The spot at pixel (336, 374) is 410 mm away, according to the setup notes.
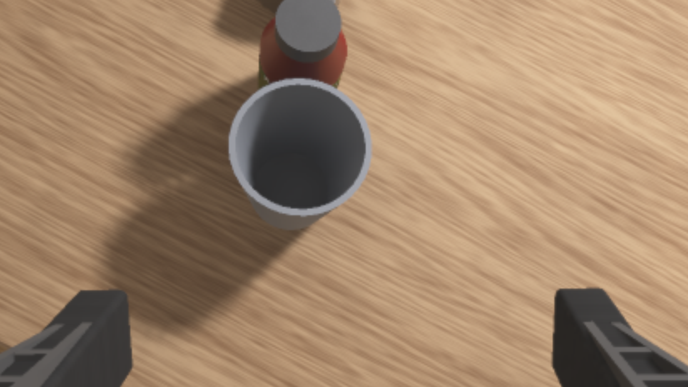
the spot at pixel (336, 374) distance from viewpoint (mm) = 410
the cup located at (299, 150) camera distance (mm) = 425
